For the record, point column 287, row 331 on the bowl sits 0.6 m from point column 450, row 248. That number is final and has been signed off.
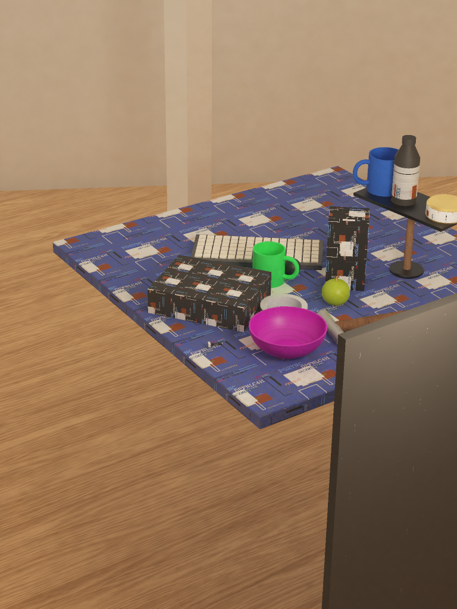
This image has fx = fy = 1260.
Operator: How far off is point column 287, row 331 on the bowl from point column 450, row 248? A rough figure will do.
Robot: 0.6 m.
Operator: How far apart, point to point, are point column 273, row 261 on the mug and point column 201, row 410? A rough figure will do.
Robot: About 1 m.
